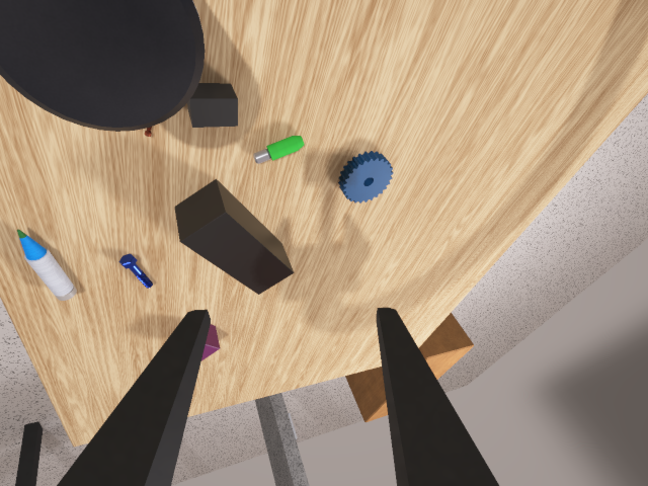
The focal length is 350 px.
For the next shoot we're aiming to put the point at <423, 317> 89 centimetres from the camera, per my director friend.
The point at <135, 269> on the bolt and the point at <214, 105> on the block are 19 centimetres apart.
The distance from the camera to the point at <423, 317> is 73.9 centimetres.
